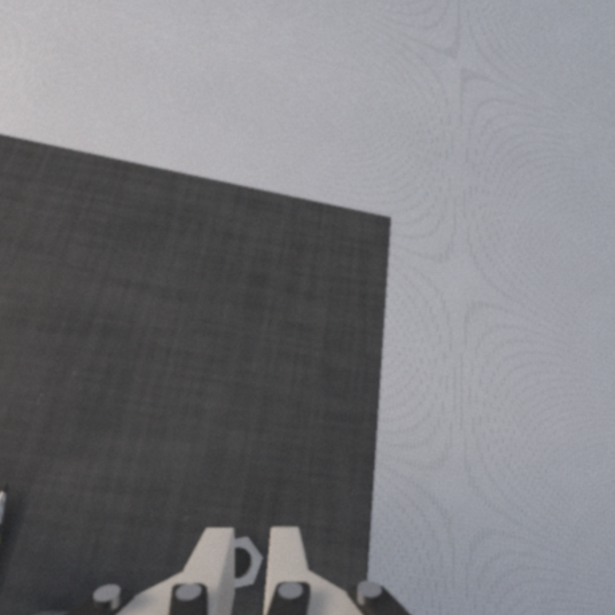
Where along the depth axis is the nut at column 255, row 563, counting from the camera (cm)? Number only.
21.6
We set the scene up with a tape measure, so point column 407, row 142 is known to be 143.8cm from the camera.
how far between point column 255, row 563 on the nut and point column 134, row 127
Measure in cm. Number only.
129.5
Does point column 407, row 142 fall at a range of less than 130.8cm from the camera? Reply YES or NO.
NO
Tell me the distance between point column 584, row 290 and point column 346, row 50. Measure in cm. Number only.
100.6
